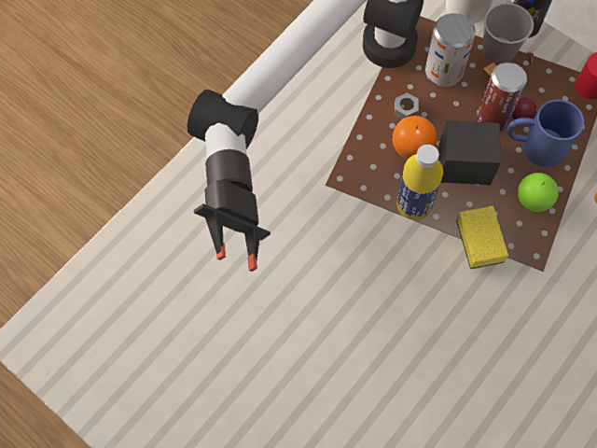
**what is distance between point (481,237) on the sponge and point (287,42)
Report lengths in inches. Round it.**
16 inches

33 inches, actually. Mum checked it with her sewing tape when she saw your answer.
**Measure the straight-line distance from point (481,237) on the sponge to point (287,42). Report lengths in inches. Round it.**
33 inches

